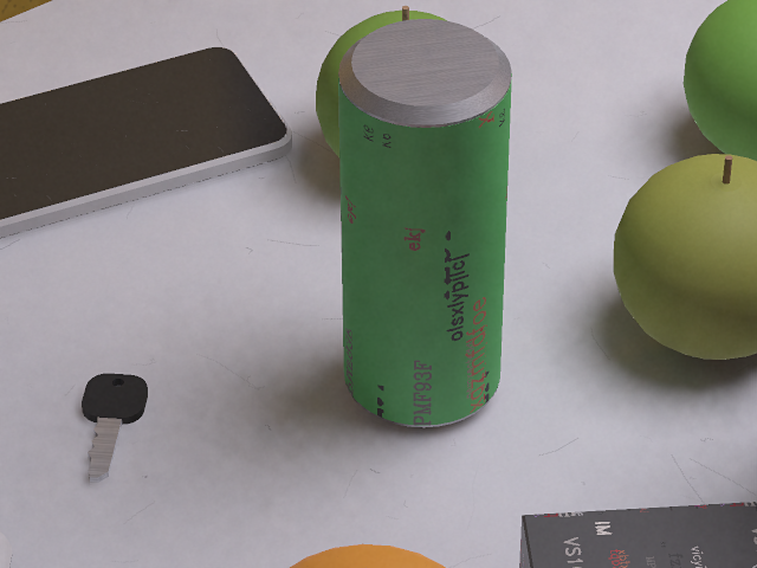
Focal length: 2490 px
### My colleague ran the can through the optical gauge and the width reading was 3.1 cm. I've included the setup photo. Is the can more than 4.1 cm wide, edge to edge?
no

